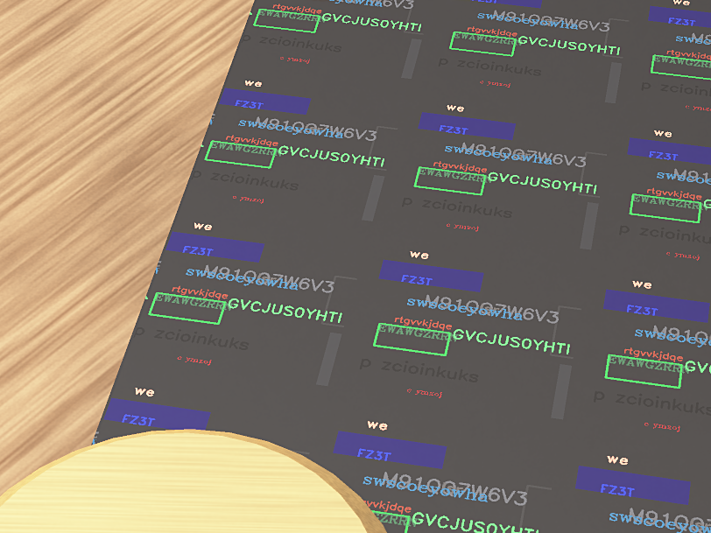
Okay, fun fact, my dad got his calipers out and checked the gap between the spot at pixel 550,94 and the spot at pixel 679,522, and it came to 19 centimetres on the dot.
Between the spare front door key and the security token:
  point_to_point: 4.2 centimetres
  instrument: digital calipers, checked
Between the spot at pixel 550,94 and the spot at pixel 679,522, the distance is 19 centimetres.
